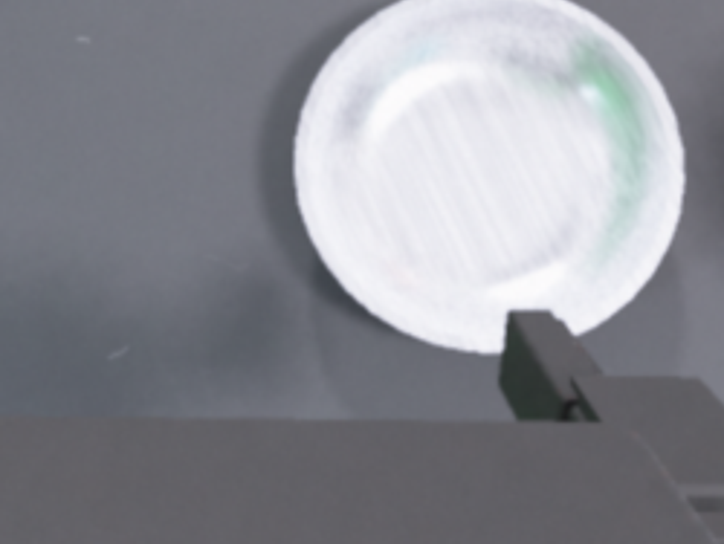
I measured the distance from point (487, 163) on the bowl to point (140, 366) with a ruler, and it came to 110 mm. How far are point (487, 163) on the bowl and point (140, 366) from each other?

110 mm.

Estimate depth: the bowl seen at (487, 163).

Approx. 272 mm.

